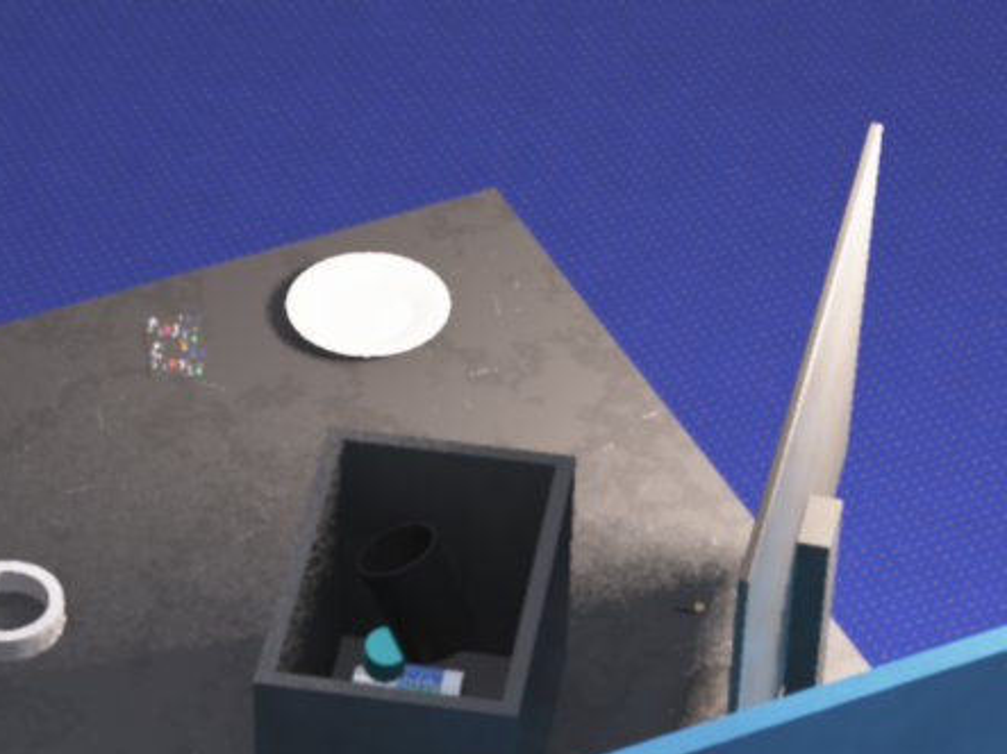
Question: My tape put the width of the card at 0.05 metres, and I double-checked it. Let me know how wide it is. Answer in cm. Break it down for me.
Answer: Real size ≈ 5.0 cm, as given
There's nothing to calculate: the width is 5.0 cm.
